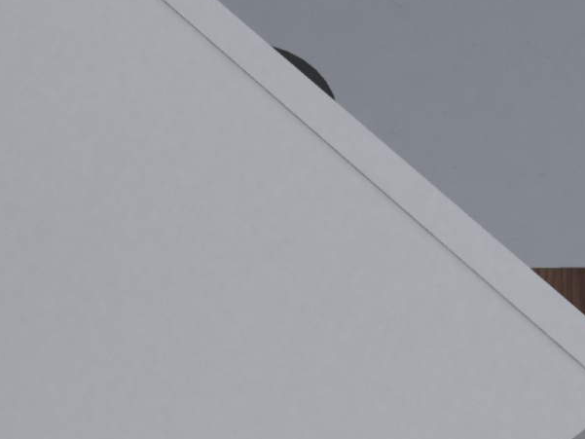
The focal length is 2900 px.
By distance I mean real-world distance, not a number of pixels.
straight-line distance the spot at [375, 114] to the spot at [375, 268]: 150.4 centimetres
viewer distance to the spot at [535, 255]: 206.1 centimetres
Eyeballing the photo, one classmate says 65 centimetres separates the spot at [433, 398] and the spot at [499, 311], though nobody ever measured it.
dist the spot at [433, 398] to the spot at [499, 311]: 2.7 centimetres
